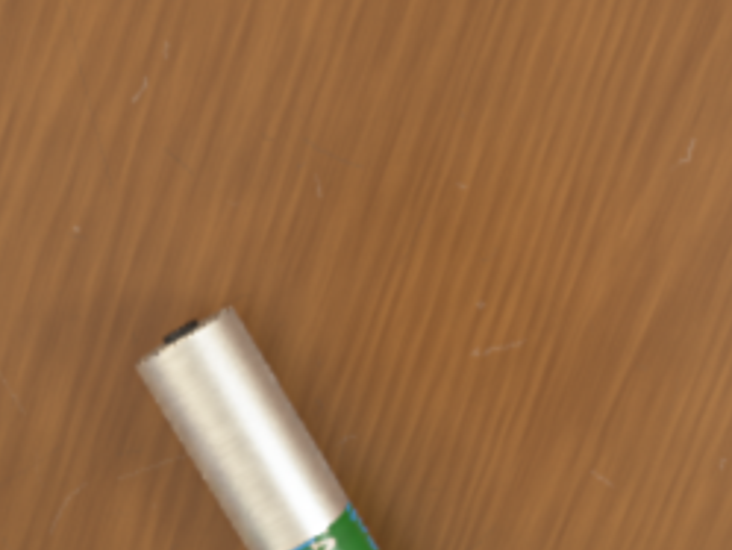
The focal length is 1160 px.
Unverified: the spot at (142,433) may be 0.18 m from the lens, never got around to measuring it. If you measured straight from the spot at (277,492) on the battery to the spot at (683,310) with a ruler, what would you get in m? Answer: 0.083 m
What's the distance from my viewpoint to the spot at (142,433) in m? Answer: It's 0.231 m away.
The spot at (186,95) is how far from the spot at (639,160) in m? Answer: 0.085 m
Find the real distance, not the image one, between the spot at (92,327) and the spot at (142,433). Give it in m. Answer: About 0.023 m, straight-line.
